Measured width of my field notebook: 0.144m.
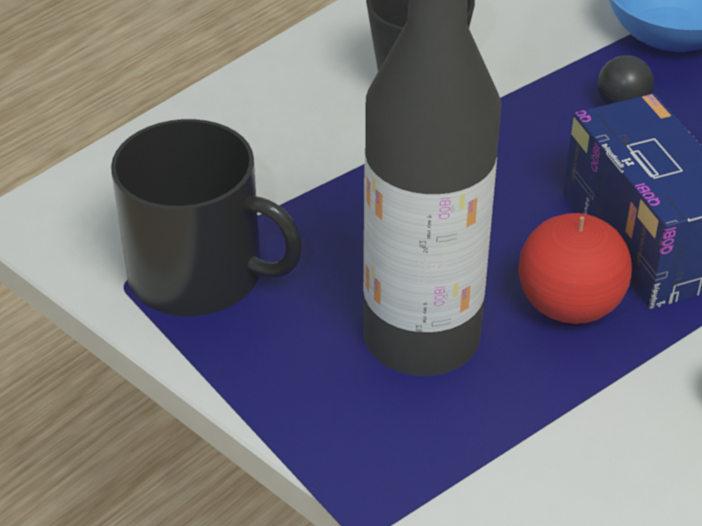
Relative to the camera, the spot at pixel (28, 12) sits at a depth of 2.462m.
